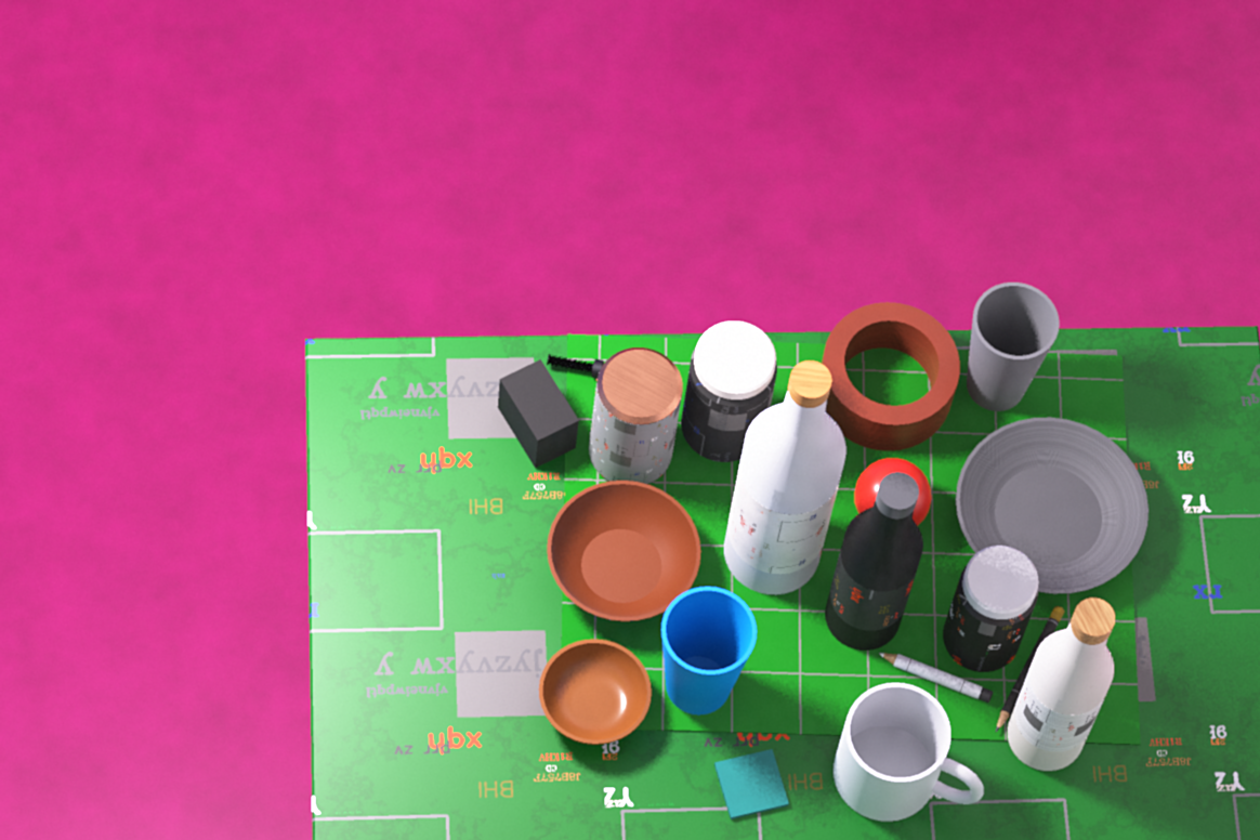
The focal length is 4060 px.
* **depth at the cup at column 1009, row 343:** 326 cm
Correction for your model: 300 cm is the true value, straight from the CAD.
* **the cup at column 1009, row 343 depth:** 300 cm
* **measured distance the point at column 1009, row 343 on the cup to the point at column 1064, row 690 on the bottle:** 34 cm
